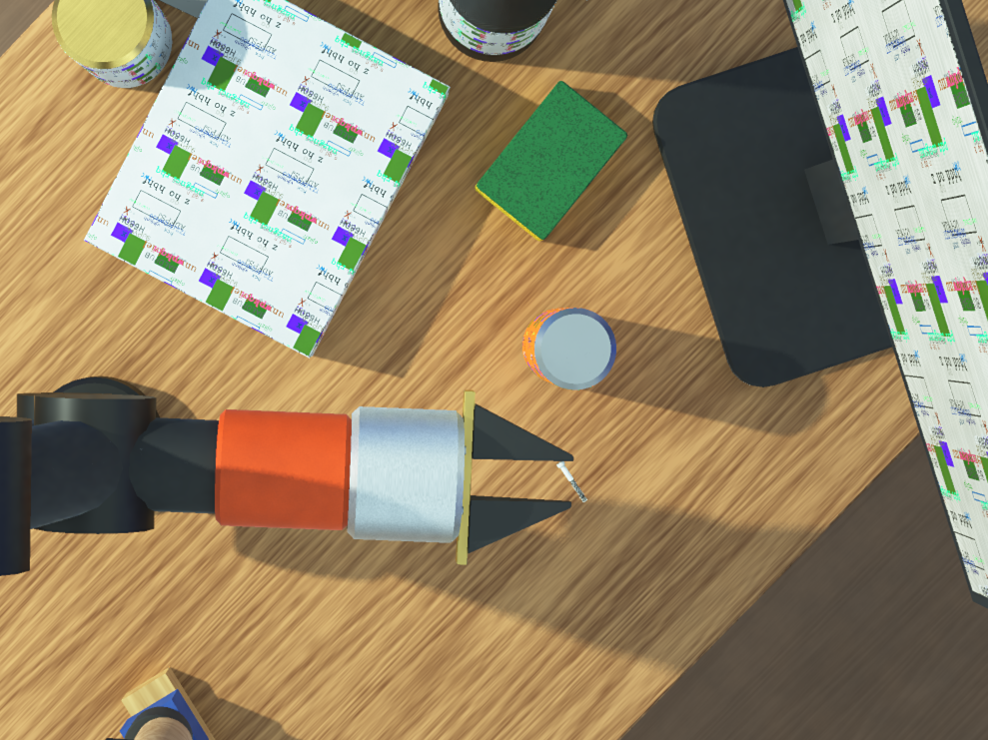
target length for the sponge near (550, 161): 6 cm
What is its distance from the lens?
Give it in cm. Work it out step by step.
Real span ≈ 9.5 cm
Edge pixels: (507, 215), (594, 107)
Apparent span = sqrt((594 - 507)^2 + (215 - 107)^2) = 139 px
Focal length ≈ 2110 px
Distance from the camera = focal length * real span / apparent span = 2110 * 9.5 / 139 = 144.2 cm
